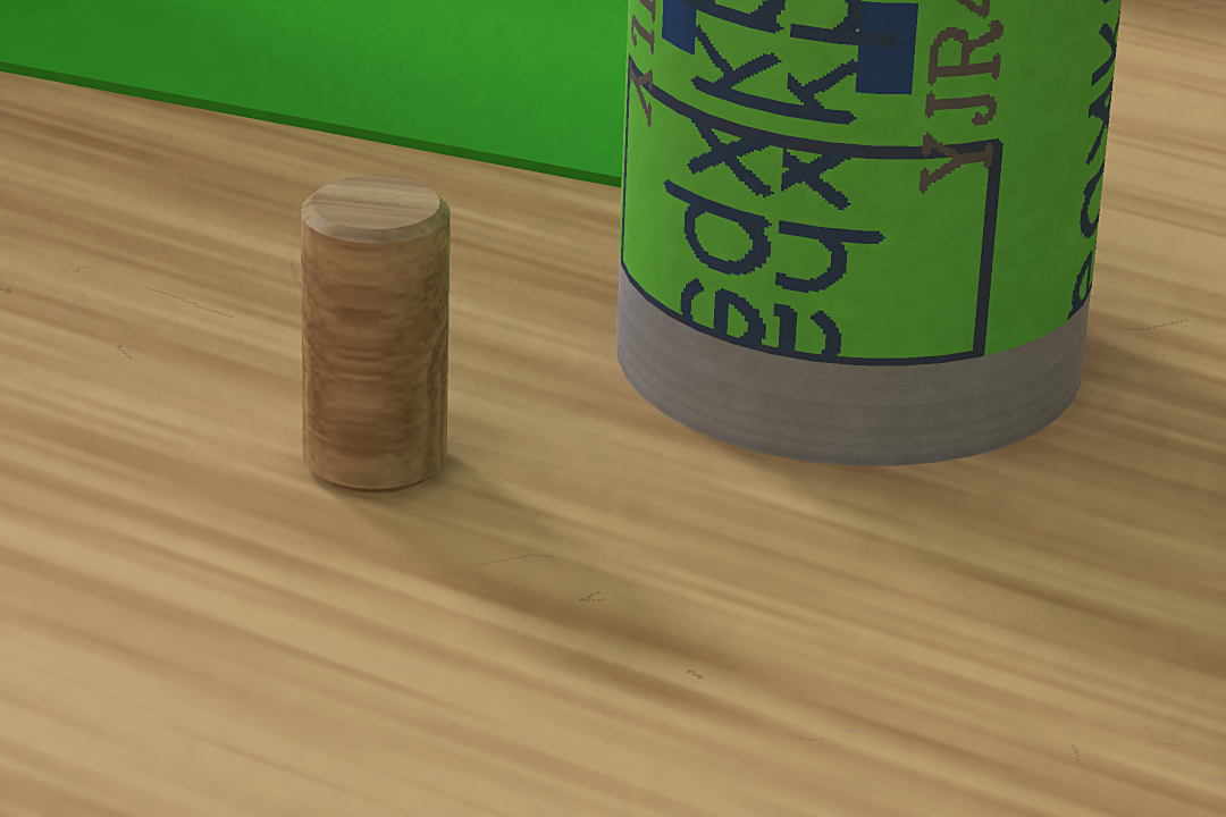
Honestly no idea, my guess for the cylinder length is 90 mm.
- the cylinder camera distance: 476 mm
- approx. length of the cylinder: 41 mm
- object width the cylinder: 19 mm
